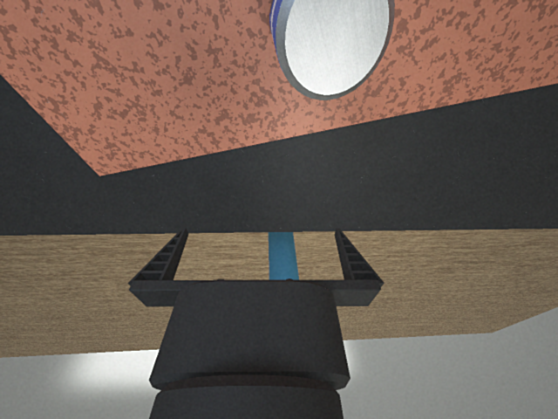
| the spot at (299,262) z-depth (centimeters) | 190.6 |
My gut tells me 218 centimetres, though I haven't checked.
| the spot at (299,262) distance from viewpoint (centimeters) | 190.6 |
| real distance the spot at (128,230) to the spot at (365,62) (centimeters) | 42.7 |
